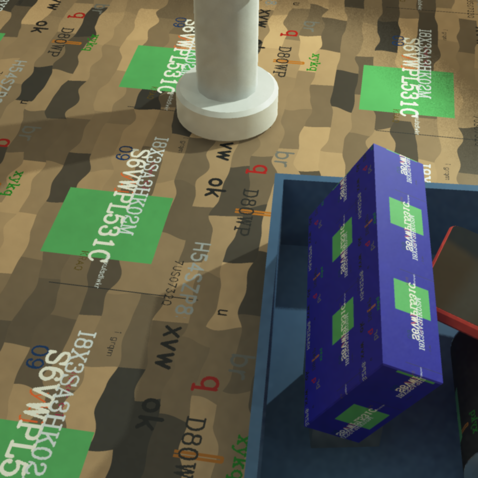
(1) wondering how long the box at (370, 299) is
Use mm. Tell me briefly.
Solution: Roughly 188 millimeters.
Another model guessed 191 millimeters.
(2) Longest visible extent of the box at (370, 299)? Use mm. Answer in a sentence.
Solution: I make the box at (370, 299) about 188 millimeters.
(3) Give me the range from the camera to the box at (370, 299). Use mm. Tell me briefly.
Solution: Depth: 512 millimeters.
